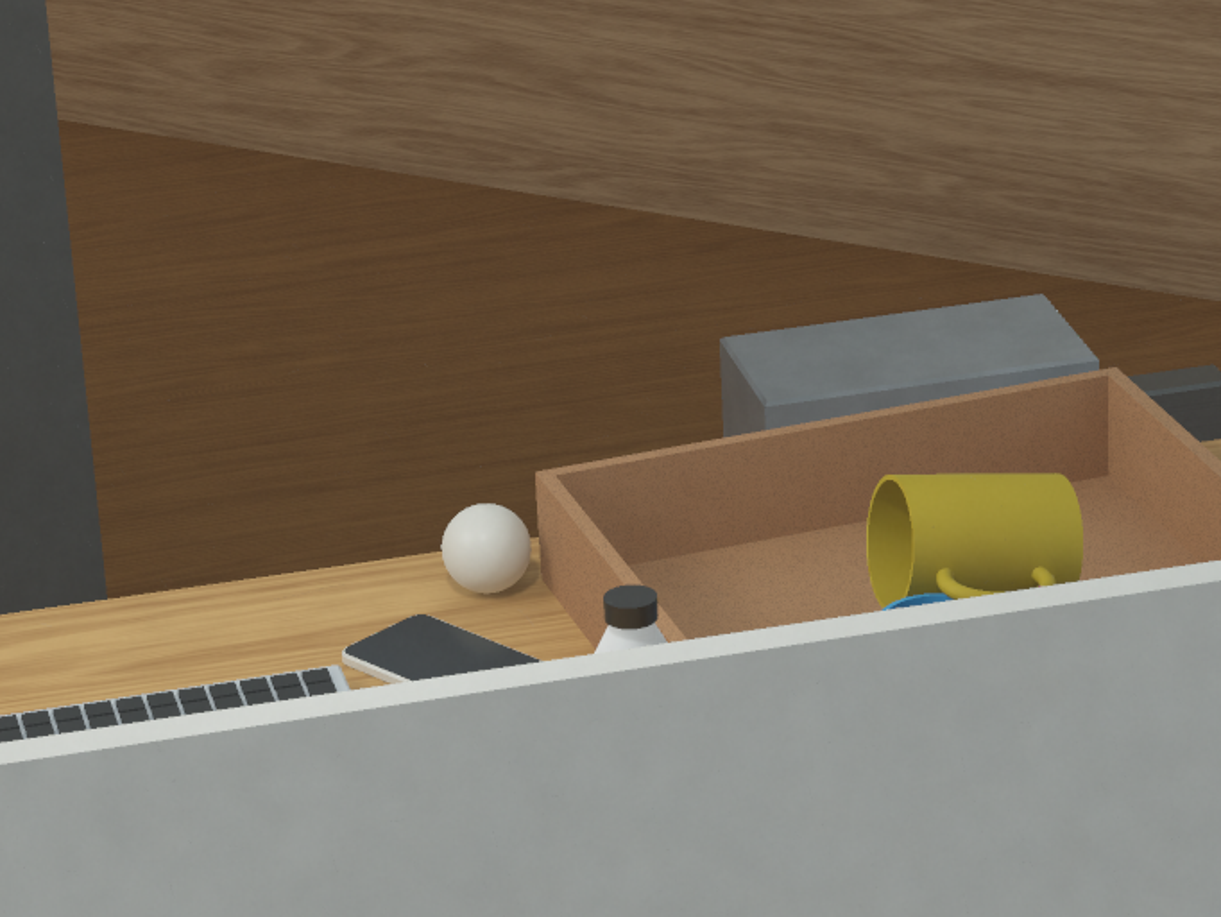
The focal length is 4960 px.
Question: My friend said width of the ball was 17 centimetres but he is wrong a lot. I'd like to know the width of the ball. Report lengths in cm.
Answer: Roughly 6 centimetres.

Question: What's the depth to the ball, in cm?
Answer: Roughly 312 centimetres.

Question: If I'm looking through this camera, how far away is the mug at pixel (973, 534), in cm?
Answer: Roughly 295 centimetres.

